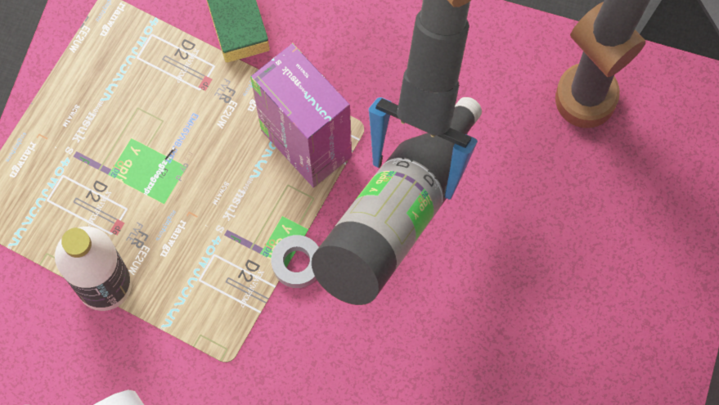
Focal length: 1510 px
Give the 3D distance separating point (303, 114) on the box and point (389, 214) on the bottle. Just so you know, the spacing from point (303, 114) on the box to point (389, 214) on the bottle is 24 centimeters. 24 centimeters
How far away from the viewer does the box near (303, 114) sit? 192 centimeters
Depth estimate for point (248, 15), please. 213 centimeters
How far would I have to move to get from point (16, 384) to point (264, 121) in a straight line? 48 centimeters
